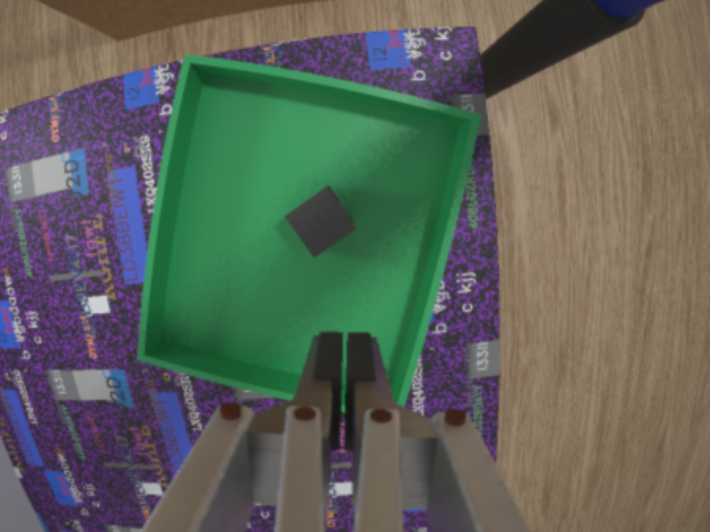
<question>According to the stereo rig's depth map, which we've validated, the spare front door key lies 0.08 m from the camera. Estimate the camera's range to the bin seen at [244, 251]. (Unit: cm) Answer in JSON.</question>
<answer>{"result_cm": 46.3}</answer>
